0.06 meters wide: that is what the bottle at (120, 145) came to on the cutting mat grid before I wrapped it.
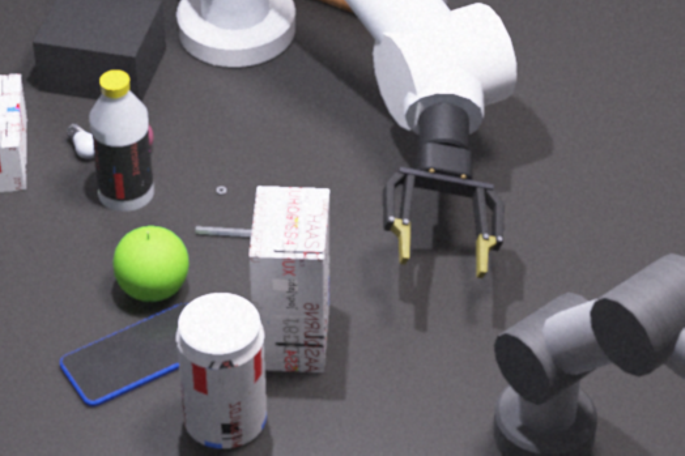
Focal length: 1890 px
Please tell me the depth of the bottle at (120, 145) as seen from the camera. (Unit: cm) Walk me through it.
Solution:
Real size ≈ 6.0 cm (your figure)
Endpoints: (93, 144), (148, 138)
Size in the image = √((148 − 93)² + (144 − 138)²) = 55 px
Depth = focal length × real size / size in the image = 1890 × 6.0 / 55 = 206.2 cm
